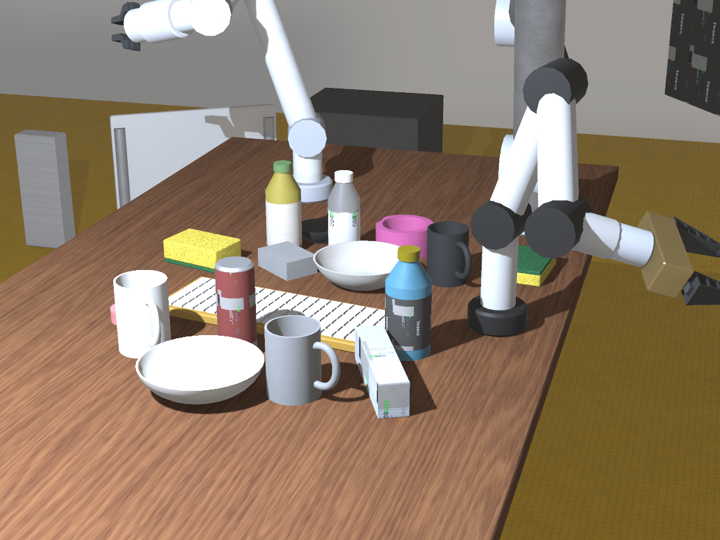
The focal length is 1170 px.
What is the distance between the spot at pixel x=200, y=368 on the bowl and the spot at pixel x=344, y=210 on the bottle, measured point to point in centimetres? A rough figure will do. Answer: Around 46 cm
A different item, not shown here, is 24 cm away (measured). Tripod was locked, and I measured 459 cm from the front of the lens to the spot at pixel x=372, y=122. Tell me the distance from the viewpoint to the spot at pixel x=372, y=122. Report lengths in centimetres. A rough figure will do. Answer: 459 cm
